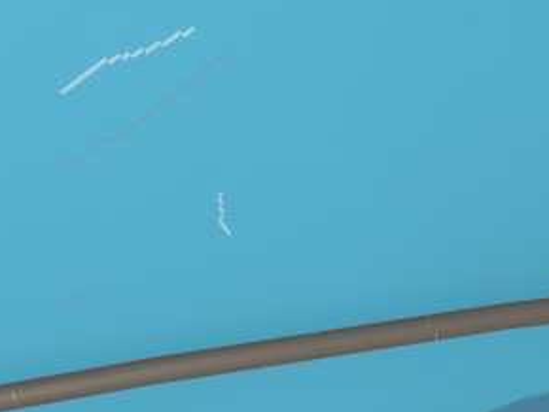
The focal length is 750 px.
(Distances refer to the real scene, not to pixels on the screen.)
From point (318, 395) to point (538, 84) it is 0.075 metres.
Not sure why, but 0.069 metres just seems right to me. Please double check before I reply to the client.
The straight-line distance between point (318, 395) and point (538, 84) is 0.075 metres.
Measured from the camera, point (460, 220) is 0.152 metres away.
